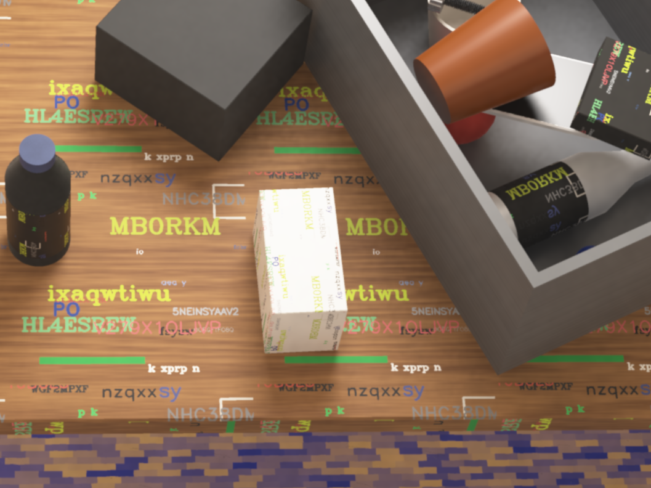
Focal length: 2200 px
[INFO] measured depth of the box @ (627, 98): 6.3 feet
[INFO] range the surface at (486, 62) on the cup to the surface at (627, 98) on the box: 0.5 feet
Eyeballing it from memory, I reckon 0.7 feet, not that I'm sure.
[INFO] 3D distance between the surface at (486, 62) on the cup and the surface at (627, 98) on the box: 0.5 feet
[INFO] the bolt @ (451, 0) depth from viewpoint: 6.6 feet
